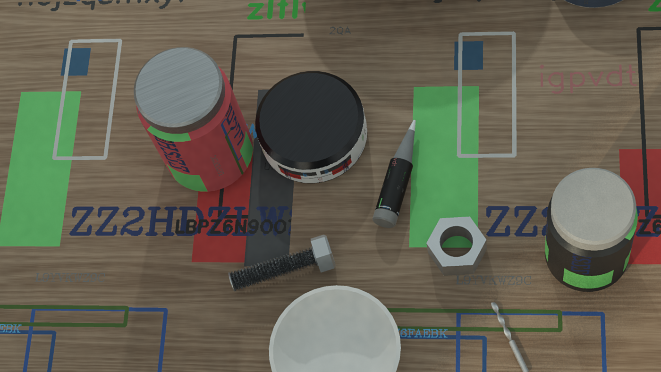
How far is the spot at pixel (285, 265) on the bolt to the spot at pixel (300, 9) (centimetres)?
approximately 23.4 cm
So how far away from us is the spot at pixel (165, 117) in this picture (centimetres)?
approximately 95.2 cm
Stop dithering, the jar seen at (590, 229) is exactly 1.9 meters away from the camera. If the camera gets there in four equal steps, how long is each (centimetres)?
47.5 cm
